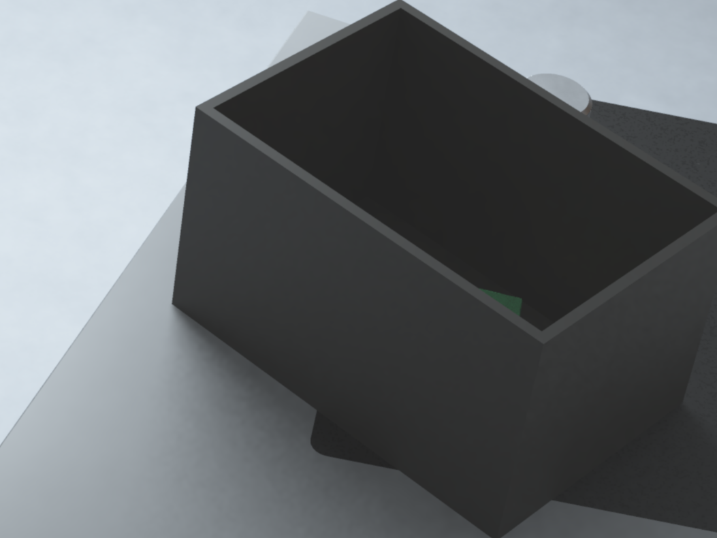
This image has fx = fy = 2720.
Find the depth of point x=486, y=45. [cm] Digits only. 387
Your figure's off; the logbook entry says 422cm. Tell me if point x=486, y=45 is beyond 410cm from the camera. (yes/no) yes
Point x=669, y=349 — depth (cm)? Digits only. 252
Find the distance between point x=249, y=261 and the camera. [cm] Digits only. 252
